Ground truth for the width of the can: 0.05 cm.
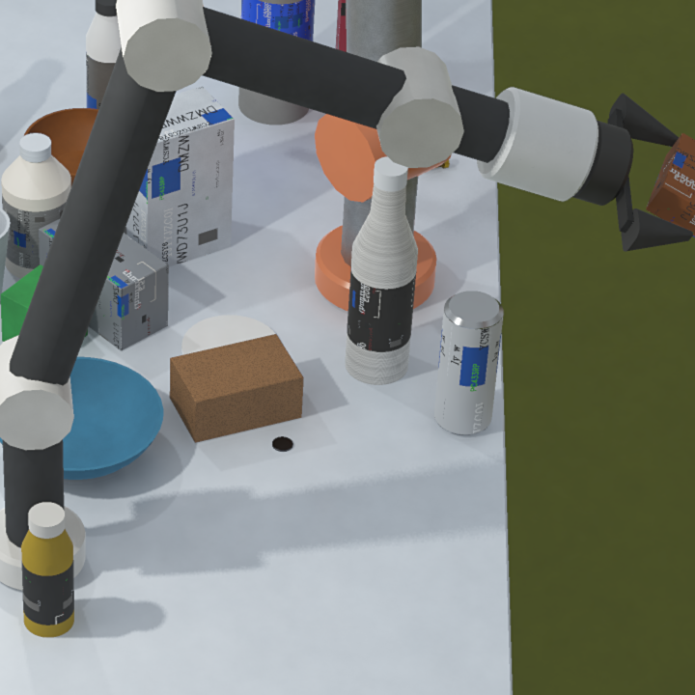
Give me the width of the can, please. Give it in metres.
About 0.05 meters, going by the photo. Is 0.05 cm a typo?

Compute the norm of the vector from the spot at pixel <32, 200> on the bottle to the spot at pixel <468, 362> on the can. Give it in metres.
about 0.46 meters

